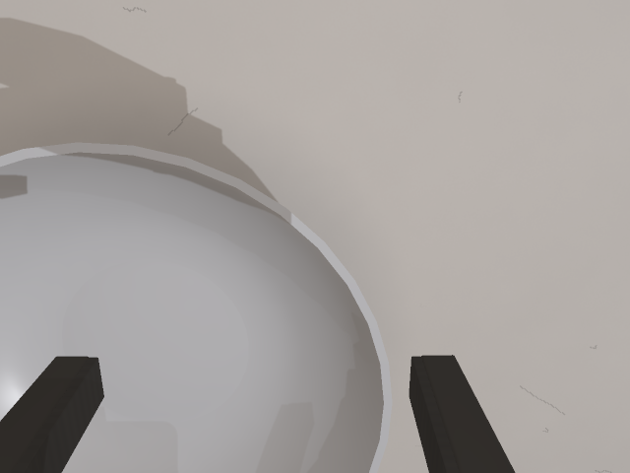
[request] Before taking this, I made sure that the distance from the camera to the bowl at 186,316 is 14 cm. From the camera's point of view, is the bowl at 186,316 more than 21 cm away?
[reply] No
